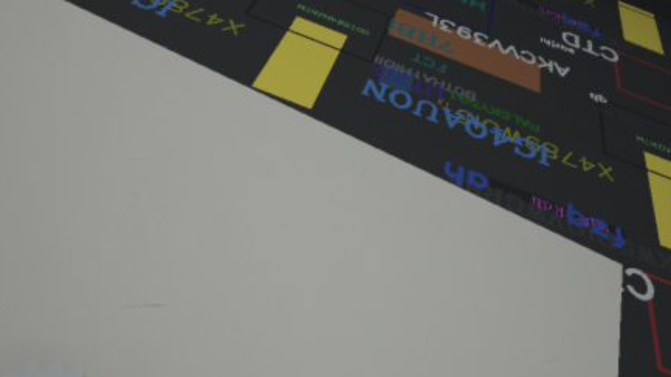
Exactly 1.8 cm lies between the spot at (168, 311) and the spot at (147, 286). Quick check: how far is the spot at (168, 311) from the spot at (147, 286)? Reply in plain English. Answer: It comes to 1.8 cm.
